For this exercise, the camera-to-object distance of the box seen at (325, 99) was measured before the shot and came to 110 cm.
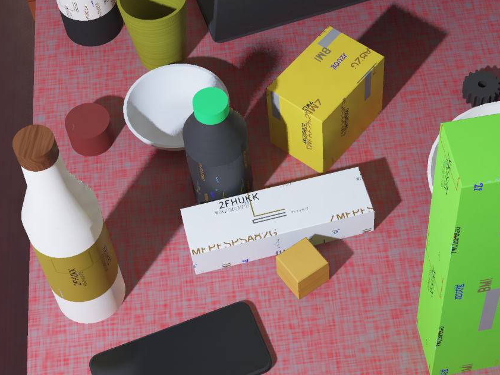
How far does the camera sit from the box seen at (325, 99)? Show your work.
Depth = 110.0 cm (your figure)
So the depth is 110.0 cm.
